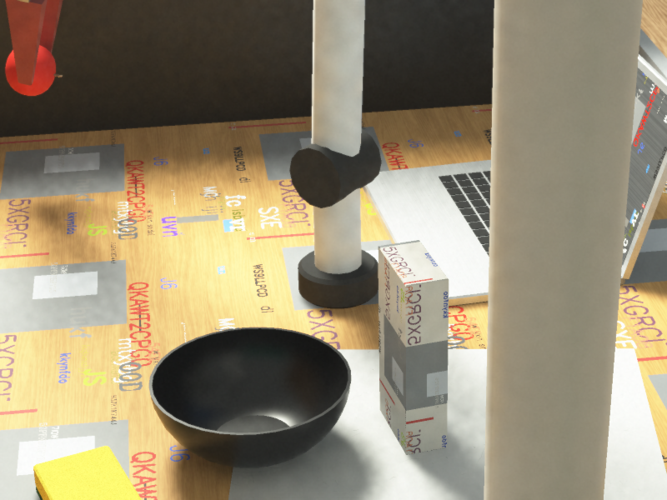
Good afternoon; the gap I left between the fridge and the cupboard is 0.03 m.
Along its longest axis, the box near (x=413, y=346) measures 0.2 m.
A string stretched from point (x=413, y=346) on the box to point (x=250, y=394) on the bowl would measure 0.2 m.
